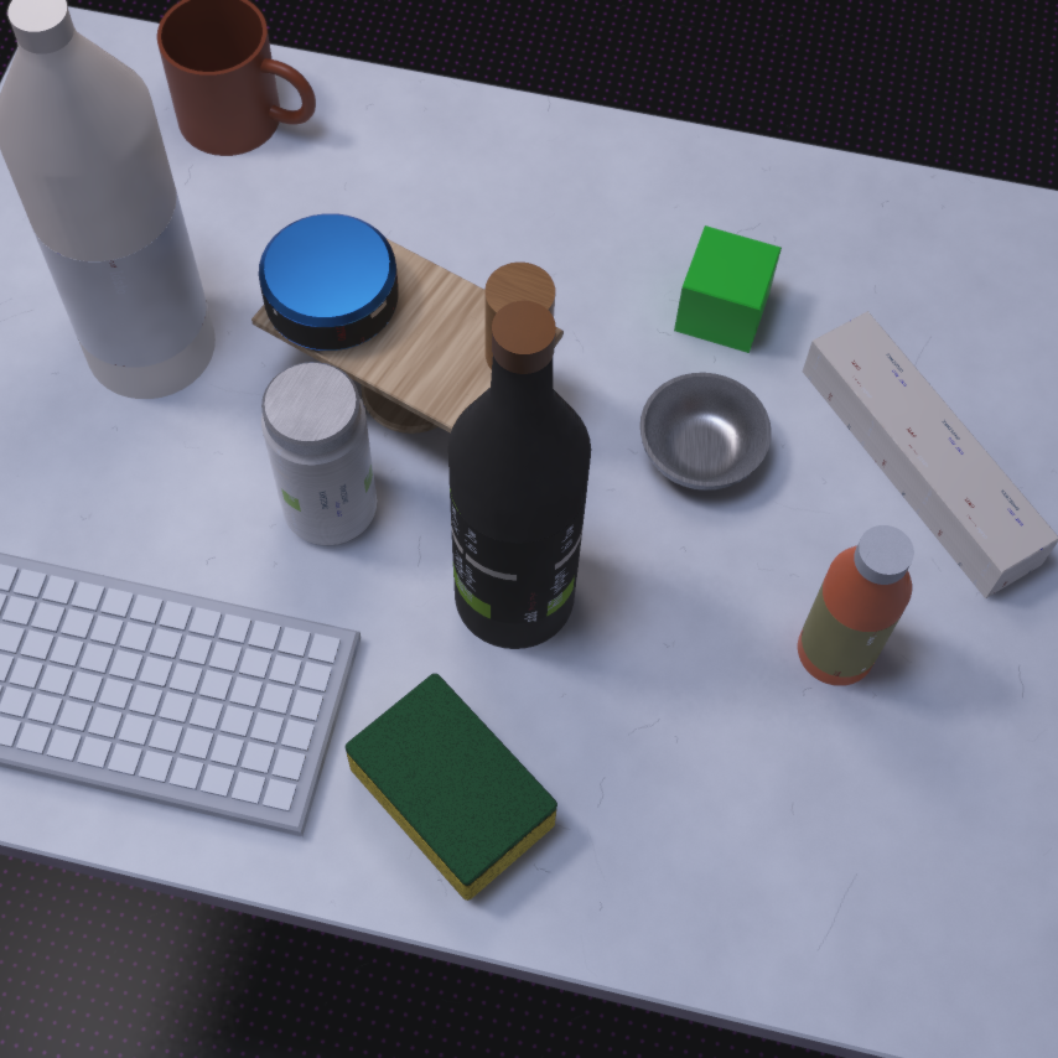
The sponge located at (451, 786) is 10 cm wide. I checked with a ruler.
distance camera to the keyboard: 131.8 cm
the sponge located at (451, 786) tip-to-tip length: 15.2 cm
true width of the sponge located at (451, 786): 10 cm
